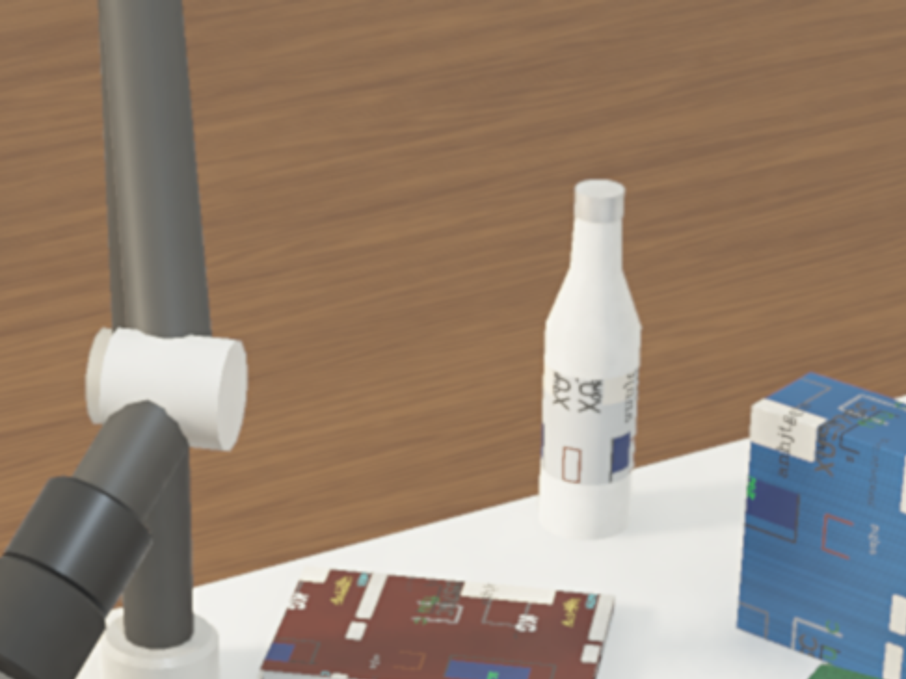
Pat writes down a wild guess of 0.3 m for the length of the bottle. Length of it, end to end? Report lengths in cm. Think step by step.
Depth ≈ 199.3 cm
Edges: (584, 540), (599, 181)
Span in pixels = √((599 − 584)² + (540 − 181)²) = 359 px
Focal length ≈ 3130 px
Actual span = depth × span in pixels ÷ focal length = 199.3 × 359 ÷ 3130 = 22.9 cm
